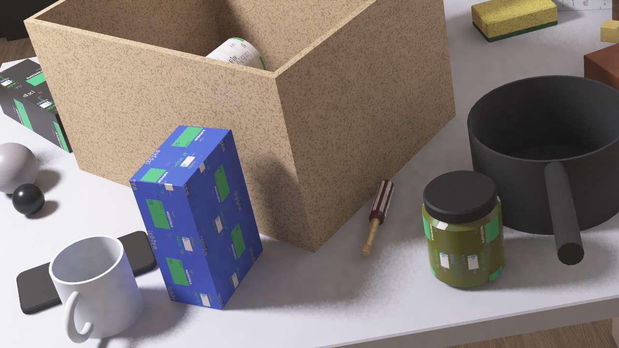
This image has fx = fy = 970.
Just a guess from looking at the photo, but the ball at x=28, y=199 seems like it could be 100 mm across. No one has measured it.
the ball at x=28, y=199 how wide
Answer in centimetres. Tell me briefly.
roughly 3.9 cm
